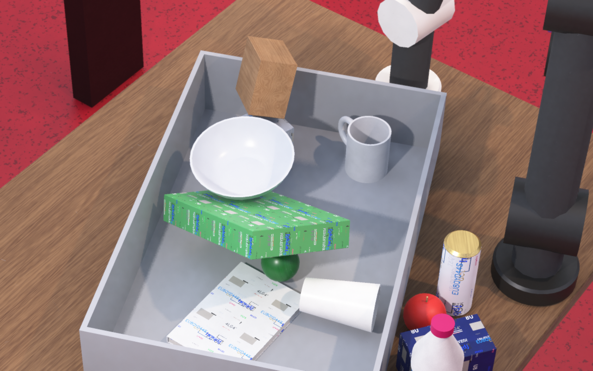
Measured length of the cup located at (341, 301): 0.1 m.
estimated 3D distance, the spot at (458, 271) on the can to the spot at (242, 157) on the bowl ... 0.3 m
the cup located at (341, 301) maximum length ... 0.1 m
